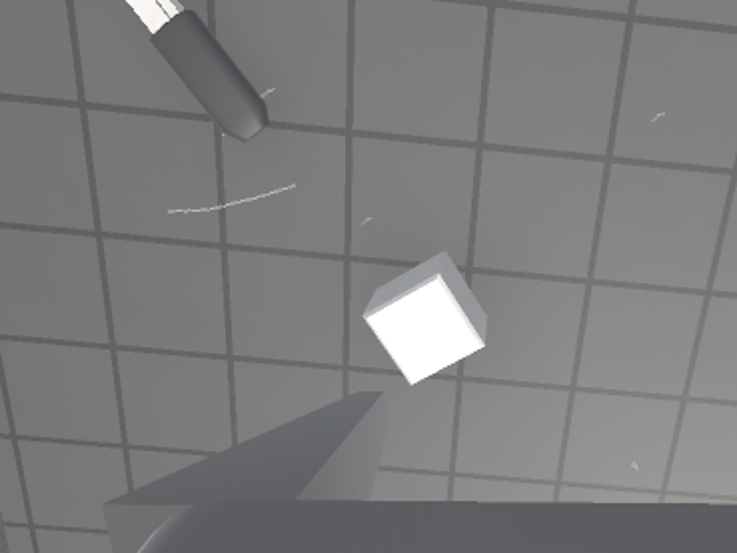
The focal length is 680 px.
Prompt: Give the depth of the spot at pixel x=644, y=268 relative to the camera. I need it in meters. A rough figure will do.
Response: 0.25 m

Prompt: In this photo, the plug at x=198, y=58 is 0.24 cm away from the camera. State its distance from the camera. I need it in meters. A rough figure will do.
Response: About 0.24 m, going by the photo. Is 0.24 cm a typo?

